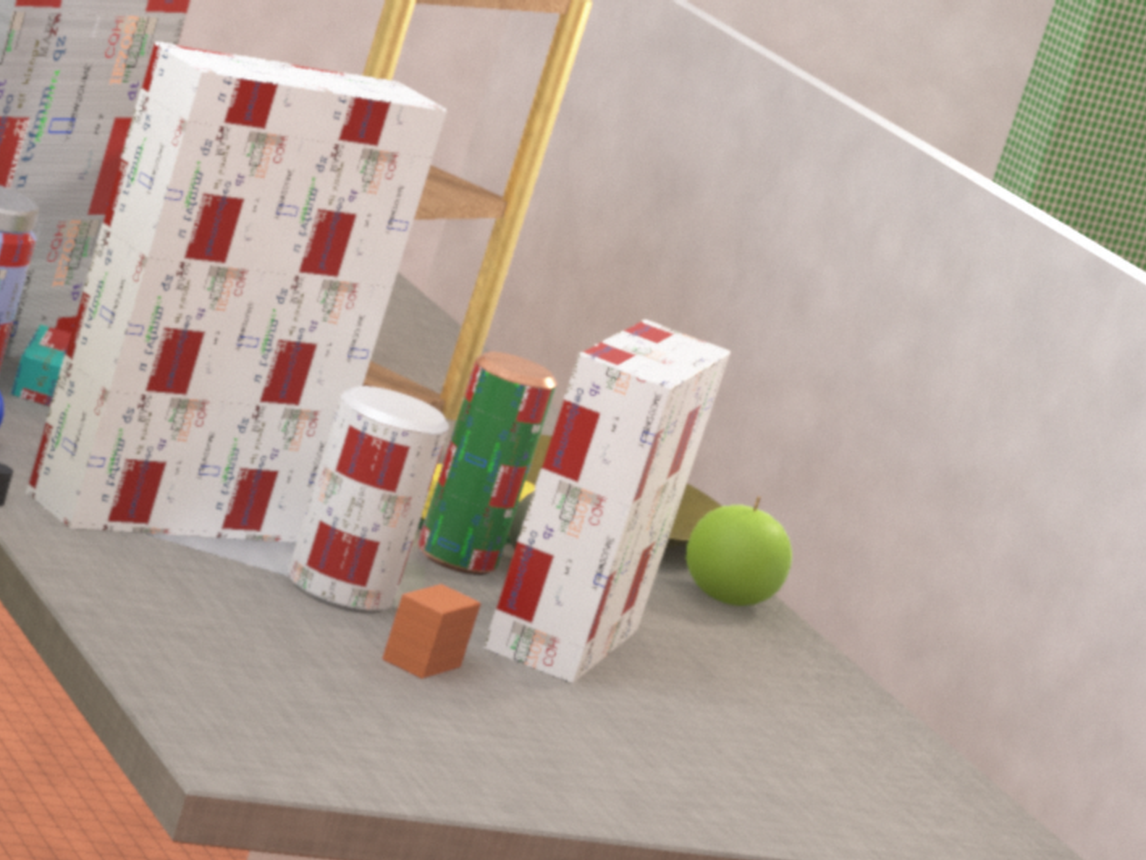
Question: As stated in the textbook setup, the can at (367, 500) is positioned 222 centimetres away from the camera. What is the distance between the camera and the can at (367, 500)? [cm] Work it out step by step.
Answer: Depth ≈ 222.0 cm (your figure)
No estimate is needed, so the answer is 222.0 cm.
